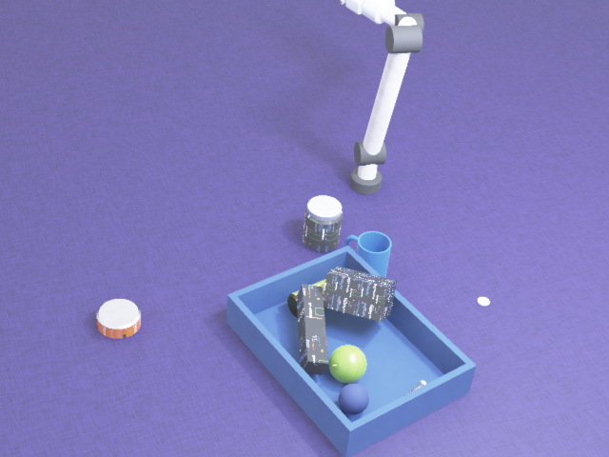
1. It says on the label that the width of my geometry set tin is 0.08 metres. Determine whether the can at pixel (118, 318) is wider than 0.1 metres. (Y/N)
N
